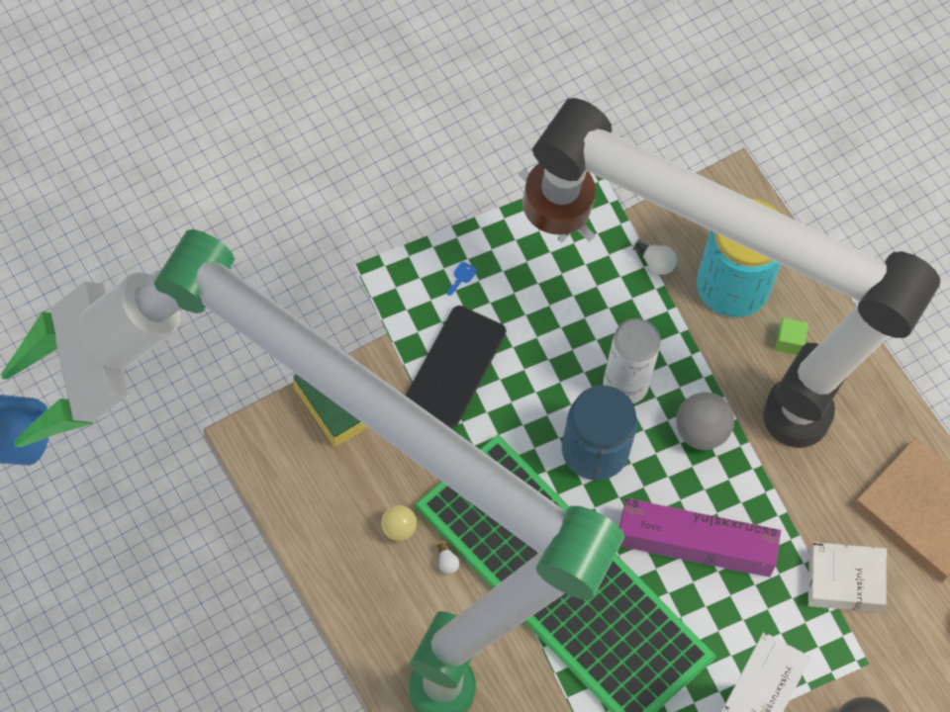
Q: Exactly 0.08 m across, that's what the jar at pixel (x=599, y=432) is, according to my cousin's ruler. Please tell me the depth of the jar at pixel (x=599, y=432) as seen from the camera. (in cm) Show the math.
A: Real span = 8.0 cm (as stated)
Opposite edges: (566, 424), (632, 441)
Apparent span = sqrt((632 - 566)^2 + (441 - 424)^2) = 68 px
Focal length: about 2440 px
Distance = focal length * real span / apparent span = 2440 * 8.0 / 68 = 287.1 cm
